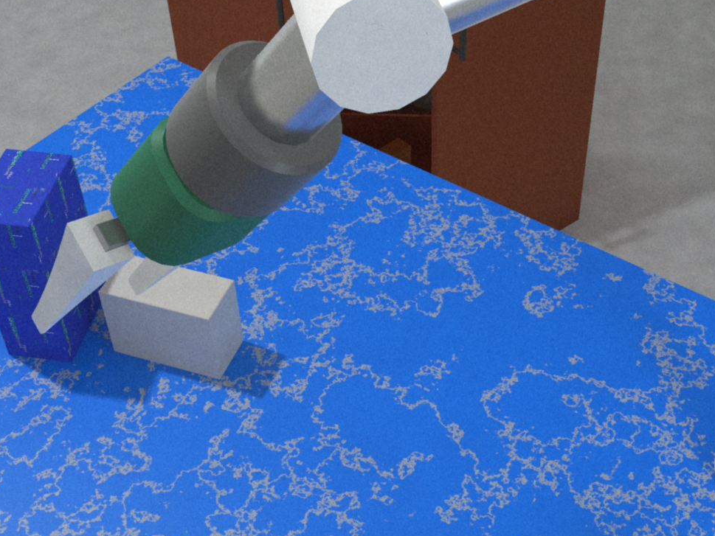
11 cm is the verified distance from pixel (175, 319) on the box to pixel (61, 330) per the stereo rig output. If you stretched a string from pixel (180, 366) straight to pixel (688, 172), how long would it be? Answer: 182.8 cm
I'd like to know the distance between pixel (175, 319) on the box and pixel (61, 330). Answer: 11 cm
